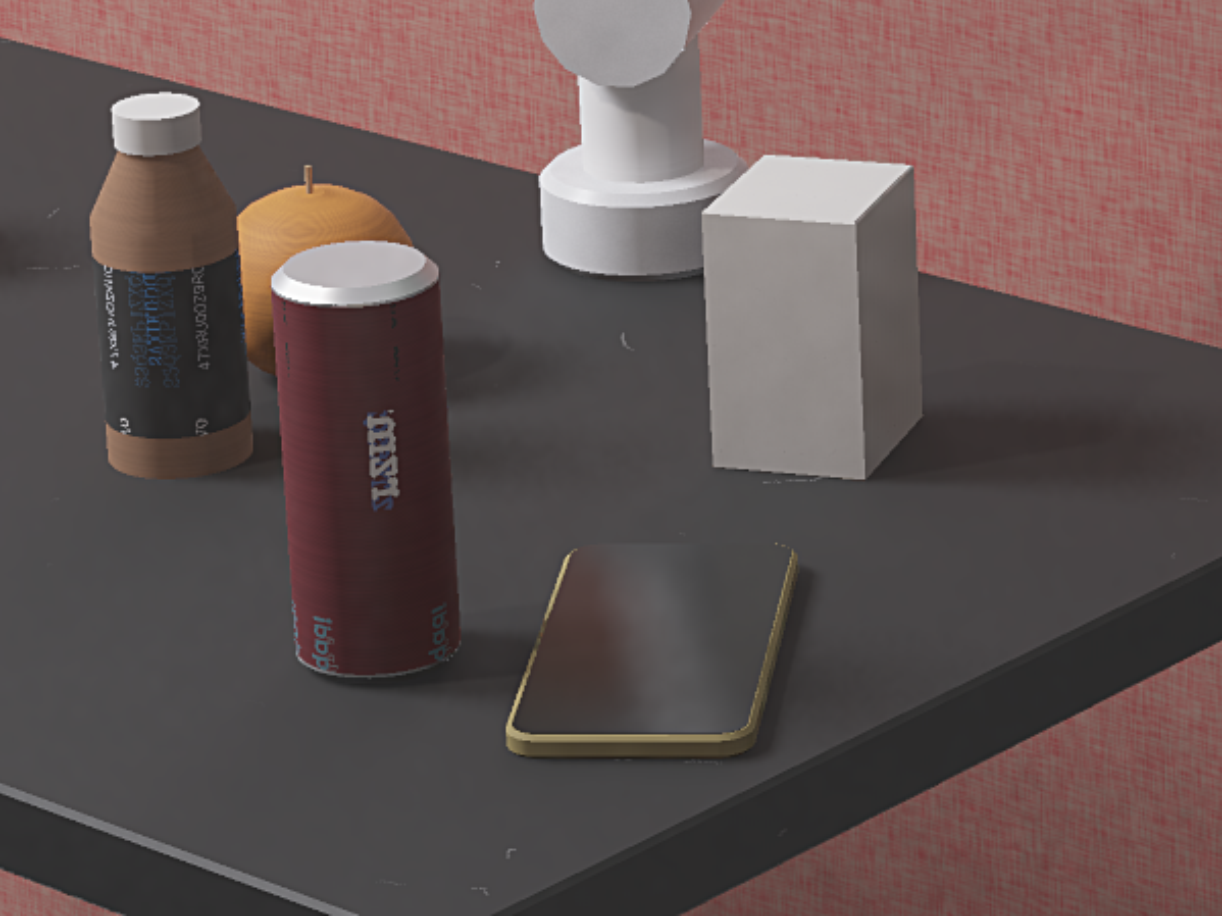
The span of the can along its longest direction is 0.14m.
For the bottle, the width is 0.05m.
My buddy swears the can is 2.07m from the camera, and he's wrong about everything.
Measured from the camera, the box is 2.11m away.
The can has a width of 0.05m.
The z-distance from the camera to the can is 1.94m.
